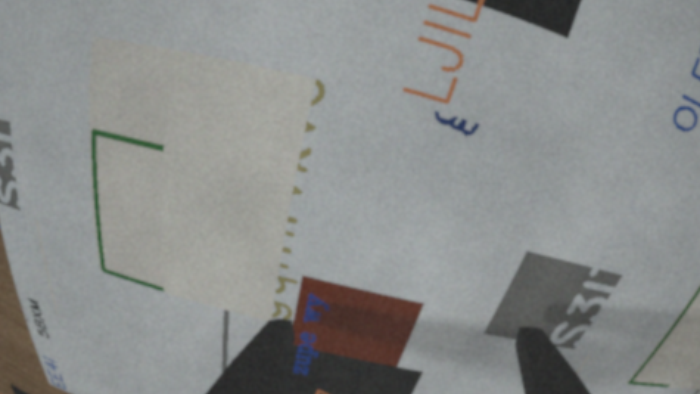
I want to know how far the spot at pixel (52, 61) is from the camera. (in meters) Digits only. 0.09
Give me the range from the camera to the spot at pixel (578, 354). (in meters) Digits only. 0.115
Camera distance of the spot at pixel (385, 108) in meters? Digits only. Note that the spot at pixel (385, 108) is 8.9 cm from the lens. 0.089
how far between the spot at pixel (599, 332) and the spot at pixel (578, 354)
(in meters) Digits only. 0.01
